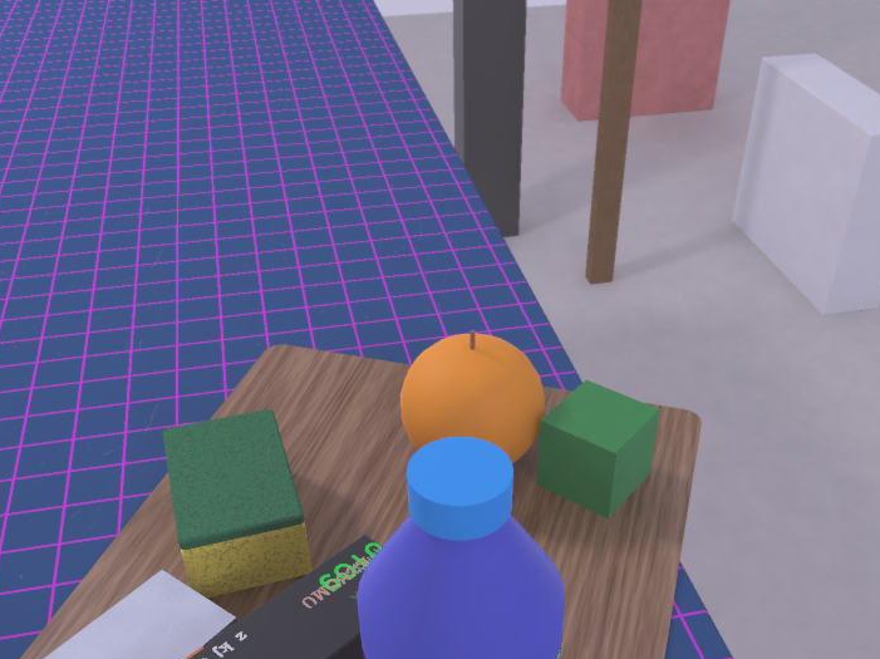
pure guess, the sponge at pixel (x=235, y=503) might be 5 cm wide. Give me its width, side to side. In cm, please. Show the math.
Depth ≈ 44.9 cm
Opposite edges: (175, 515), (296, 491)
Size in pixels = √((296 - 175)² + (515 - 491)²) = 123 px
Focal length ≈ 970 px
Physical size = depth · size in pixels / focal length = 44.9 · 123 / 970 = 5.7 cm
